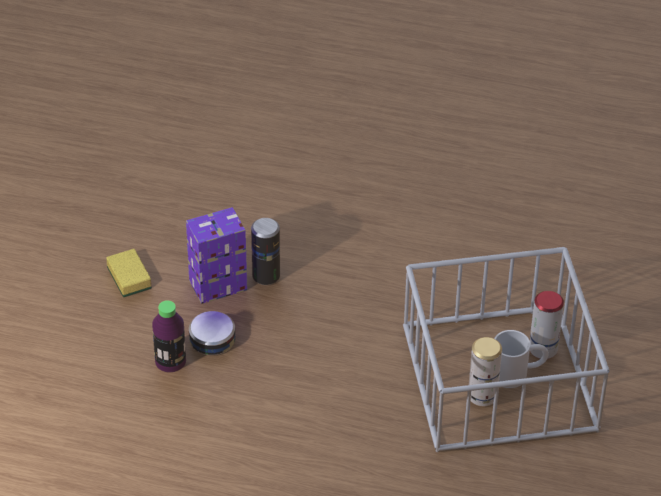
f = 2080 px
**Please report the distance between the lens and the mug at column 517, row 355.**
3.7 metres.

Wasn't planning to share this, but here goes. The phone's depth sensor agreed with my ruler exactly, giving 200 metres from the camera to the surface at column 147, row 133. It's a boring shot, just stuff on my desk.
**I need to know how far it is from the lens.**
200 metres can't be right. It looks like about 4.23 metres.

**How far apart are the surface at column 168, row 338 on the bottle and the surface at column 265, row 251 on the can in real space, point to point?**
0.27 metres.

